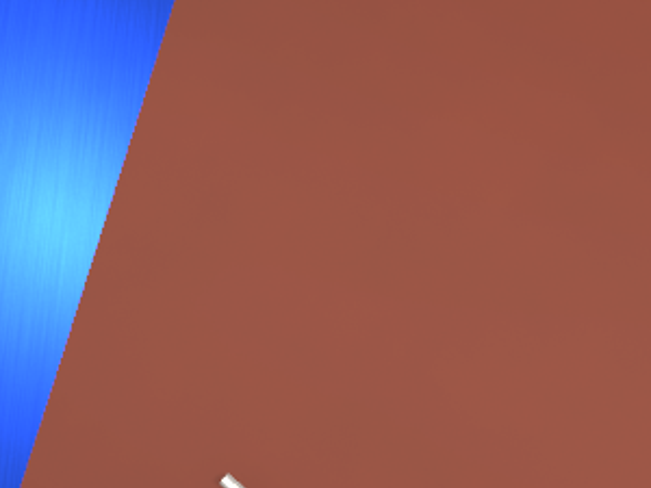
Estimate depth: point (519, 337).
188 mm
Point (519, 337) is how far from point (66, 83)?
145 mm
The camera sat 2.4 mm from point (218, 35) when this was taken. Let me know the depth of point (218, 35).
Roughly 209 mm. The 2.4 mm figure must have the wrong number or unit.
